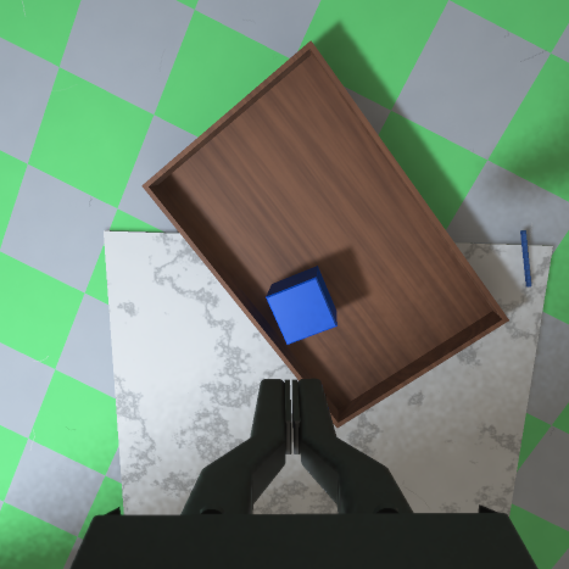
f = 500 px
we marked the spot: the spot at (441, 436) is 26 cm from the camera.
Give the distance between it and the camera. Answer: 26 cm
